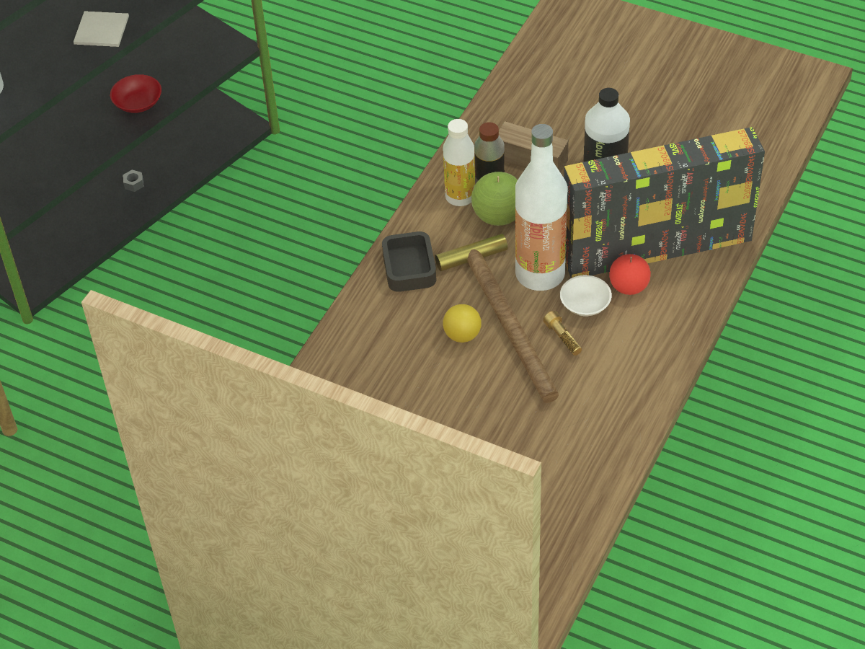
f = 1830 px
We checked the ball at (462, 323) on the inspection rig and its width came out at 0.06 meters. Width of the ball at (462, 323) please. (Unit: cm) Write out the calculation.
Actual size ≈ 6.0 cm (your figure)
No estimate is needed, so the answer is 6.0 cm.
